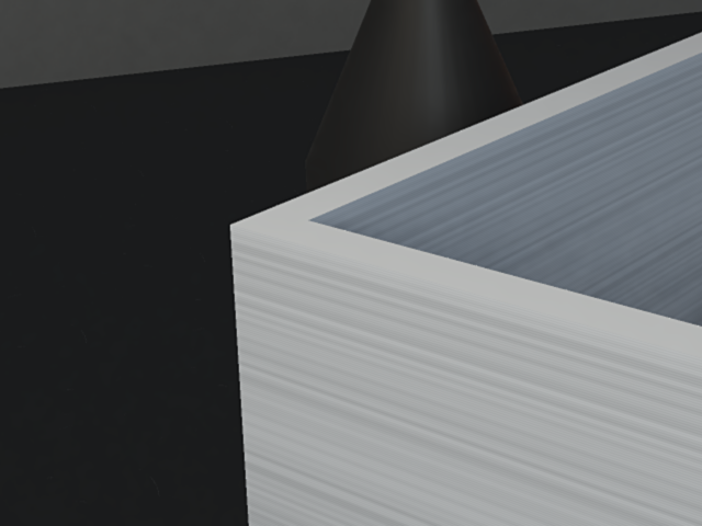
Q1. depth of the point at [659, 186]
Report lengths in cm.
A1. 49.1 centimeters.

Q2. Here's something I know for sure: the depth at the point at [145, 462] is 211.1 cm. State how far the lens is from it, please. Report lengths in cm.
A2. 211.1 centimeters.

